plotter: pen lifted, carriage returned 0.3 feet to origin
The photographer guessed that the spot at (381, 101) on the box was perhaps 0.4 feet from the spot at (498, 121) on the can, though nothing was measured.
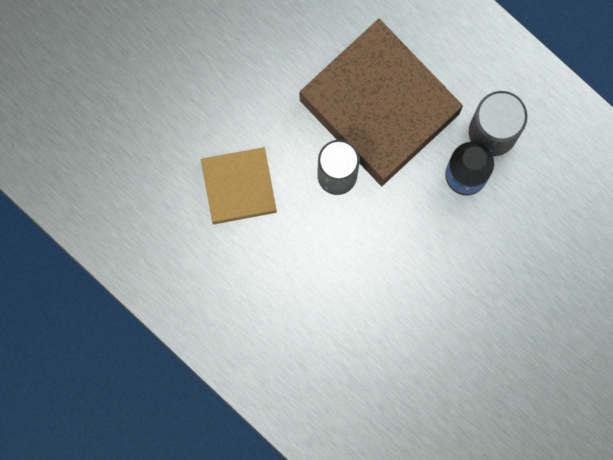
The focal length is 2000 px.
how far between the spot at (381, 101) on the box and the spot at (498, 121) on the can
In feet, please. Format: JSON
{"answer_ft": 0.5}
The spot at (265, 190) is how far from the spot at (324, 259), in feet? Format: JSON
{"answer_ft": 0.4}
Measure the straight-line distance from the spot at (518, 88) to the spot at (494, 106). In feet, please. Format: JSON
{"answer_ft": 0.5}
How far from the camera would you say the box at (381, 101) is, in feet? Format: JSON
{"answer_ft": 8.5}
